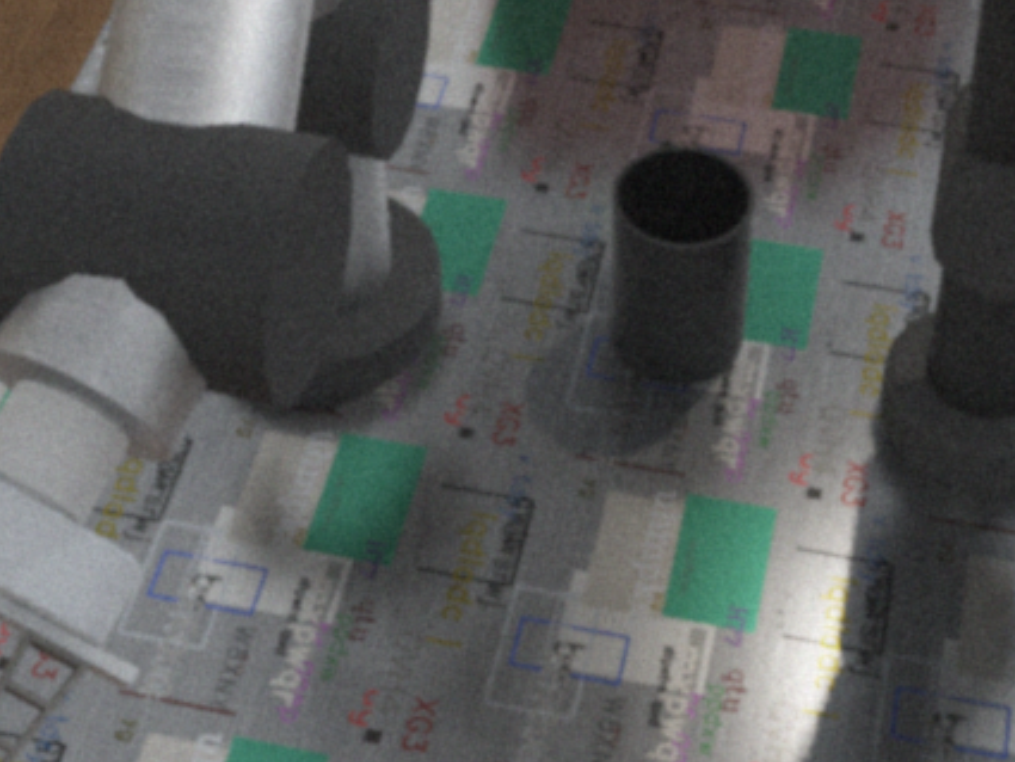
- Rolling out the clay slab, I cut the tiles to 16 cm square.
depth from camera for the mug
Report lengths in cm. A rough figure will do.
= 122
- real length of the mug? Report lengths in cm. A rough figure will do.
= 13
